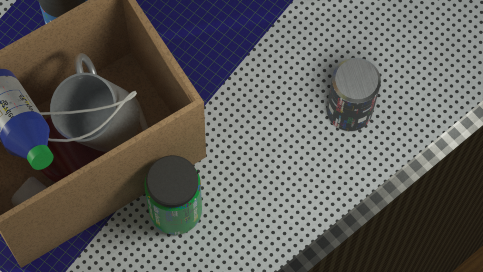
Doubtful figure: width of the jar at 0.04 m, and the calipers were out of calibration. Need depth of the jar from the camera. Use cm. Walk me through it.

Physical size ≈ 7.2 cm
Opposite edges: (146, 196), (201, 193)
Size in the image = √((201 − 146)² + (196 − 193)²) = 55 px
Focal length ≈ 1420 px
Distance = focal length × physical size / size in the image = 1420 × 7.2 / 55 = 185.9 cm
